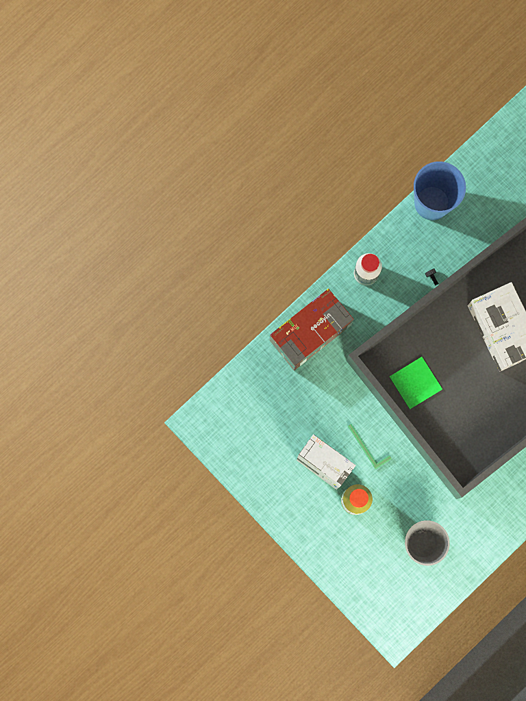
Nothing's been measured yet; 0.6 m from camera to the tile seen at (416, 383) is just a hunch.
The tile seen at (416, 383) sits 2.5 m from the camera.
